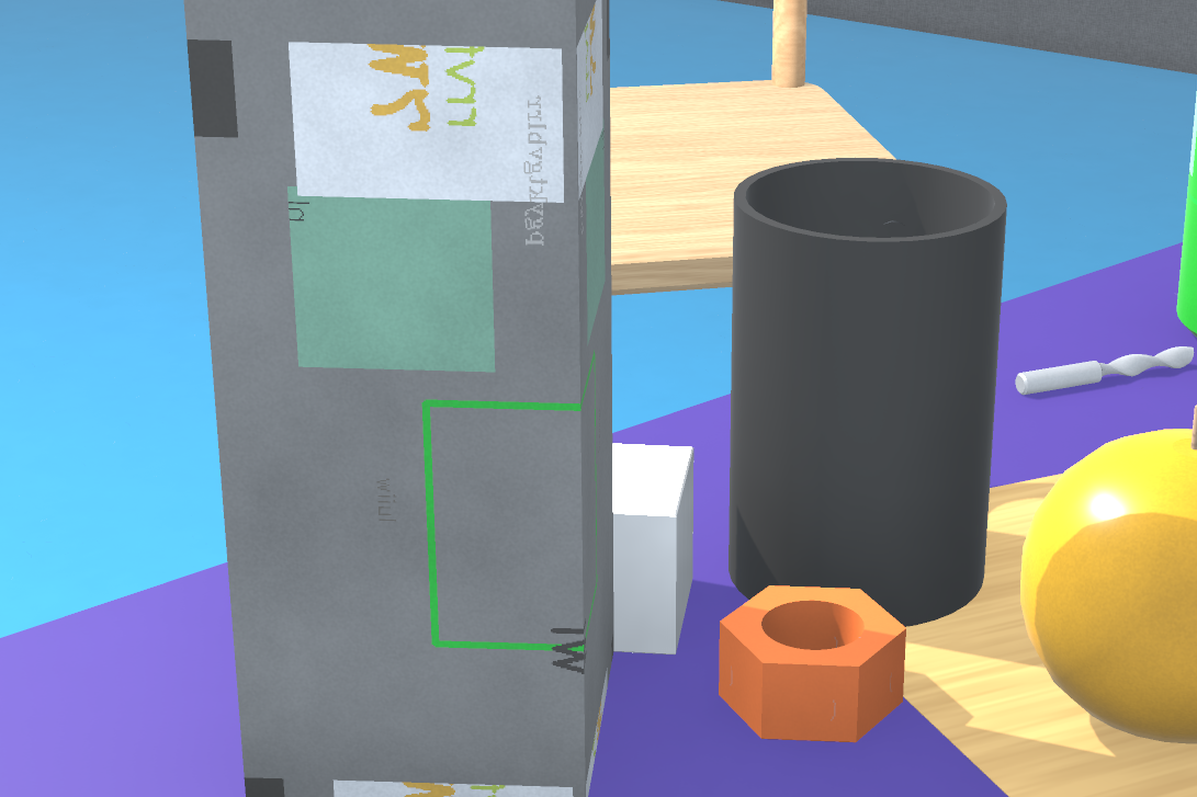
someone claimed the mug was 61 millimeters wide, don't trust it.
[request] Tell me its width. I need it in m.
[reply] 0.067
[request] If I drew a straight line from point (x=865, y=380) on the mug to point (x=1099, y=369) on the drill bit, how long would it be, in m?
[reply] 0.198
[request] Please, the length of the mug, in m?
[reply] 0.115
